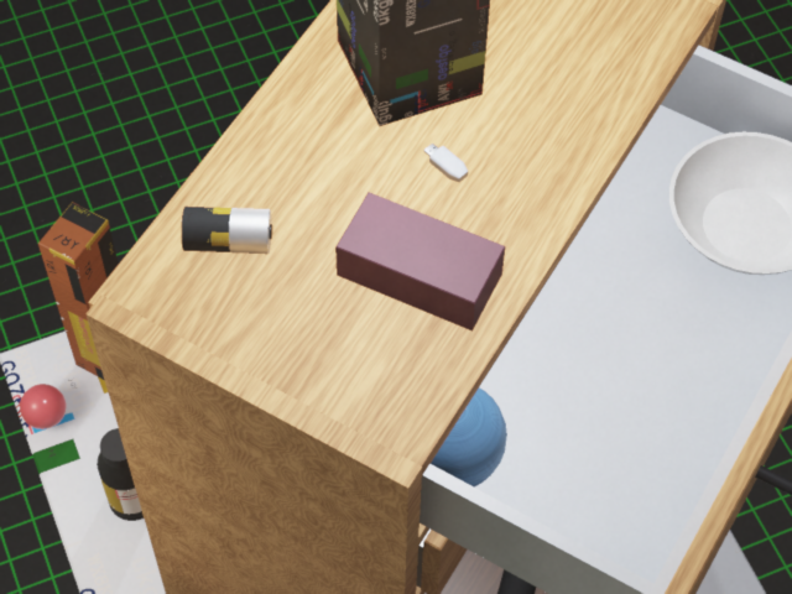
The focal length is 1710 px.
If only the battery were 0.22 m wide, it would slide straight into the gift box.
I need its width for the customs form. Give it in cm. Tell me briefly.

About 2.5 centimetres.

